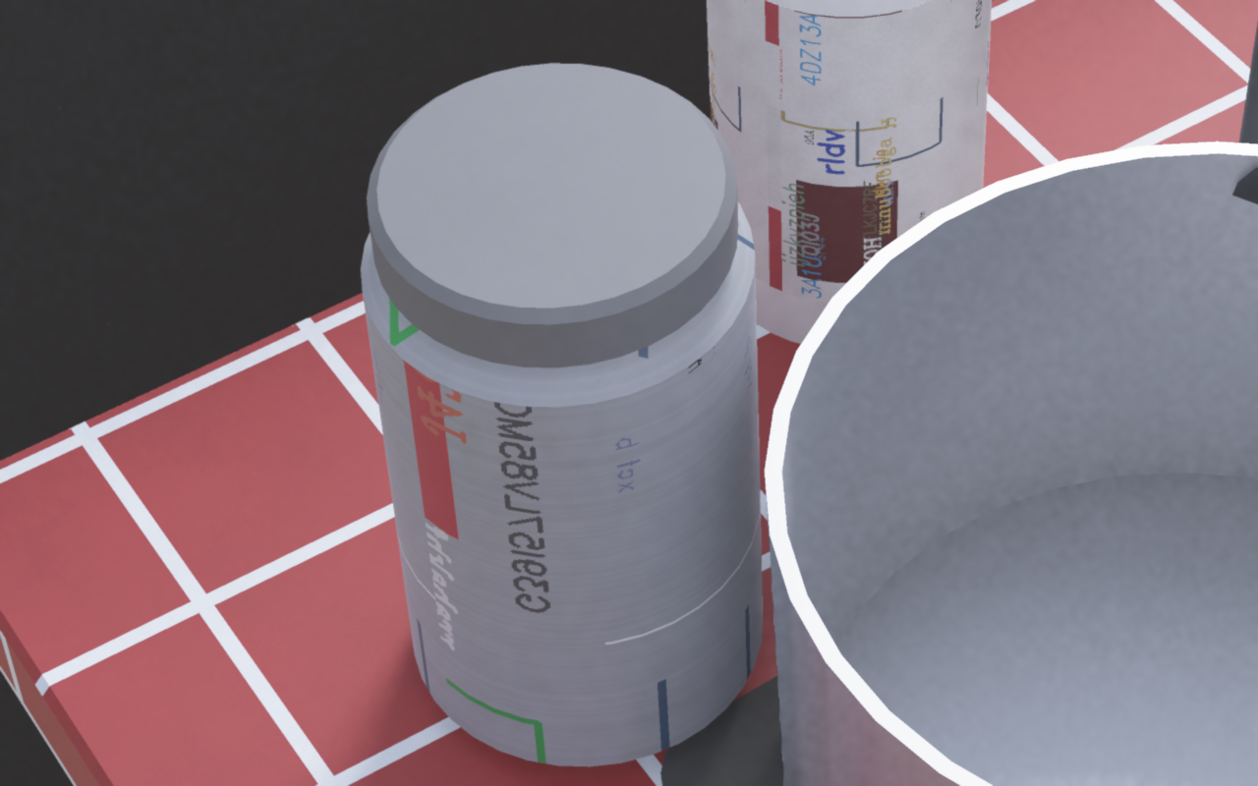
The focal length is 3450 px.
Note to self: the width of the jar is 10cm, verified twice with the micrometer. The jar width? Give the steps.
Actual span: about 10.0 cm, as given
There's nothing to calculate: the width is 10.0 cm.
